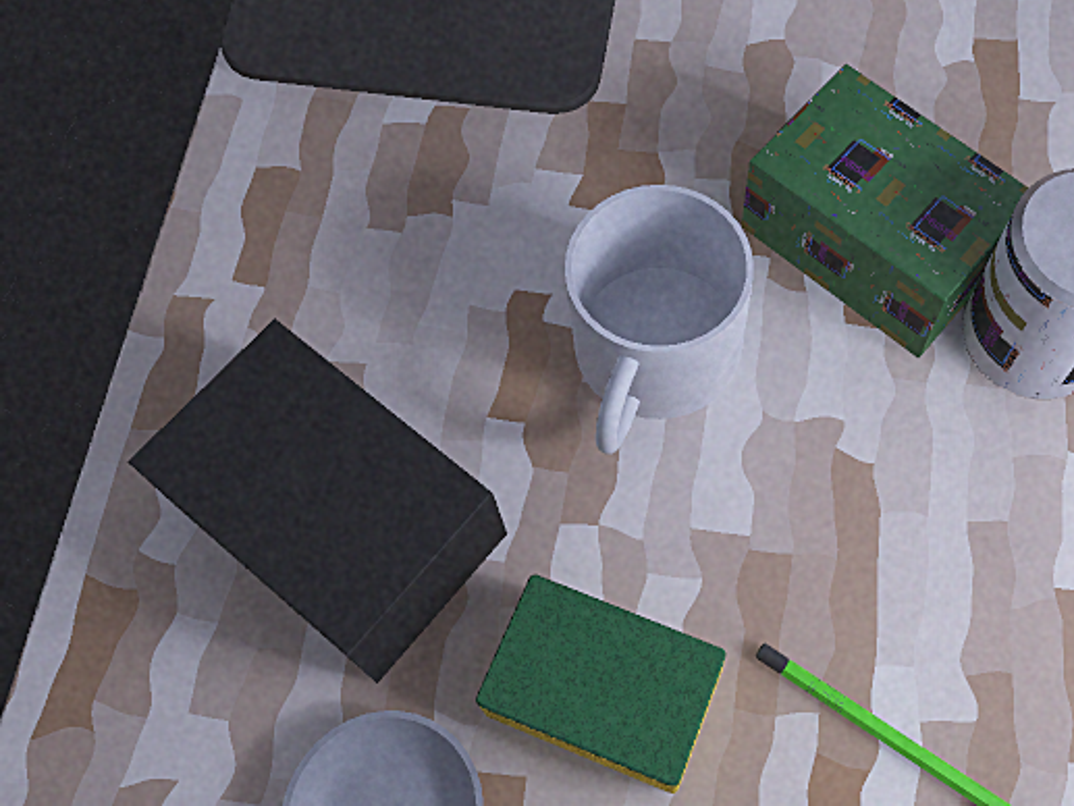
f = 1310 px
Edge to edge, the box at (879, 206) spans 123 mm.
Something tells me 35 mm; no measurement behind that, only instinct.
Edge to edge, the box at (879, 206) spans 123 mm.
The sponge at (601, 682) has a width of 64 mm.
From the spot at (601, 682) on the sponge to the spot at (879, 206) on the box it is 259 mm.
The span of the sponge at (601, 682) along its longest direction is 94 mm.
